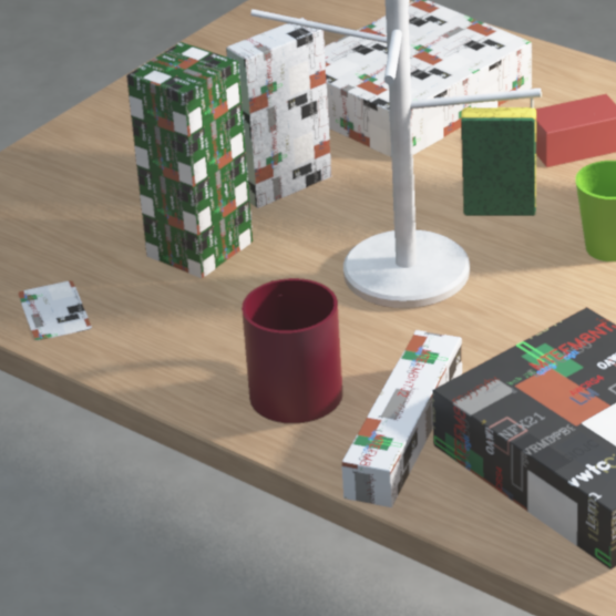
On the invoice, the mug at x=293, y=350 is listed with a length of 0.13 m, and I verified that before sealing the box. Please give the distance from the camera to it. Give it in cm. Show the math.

Real span = 13.0 cm (given)
Opposite edges: (287, 278), (298, 423)
Span in the image = √((298 - 287)² + (423 - 278)²) = 145 px
Focal length ≈ 2270 px
Depth = focal length · real span / span in the image = 2270 · 13.0 / 145 = 203.5 cm
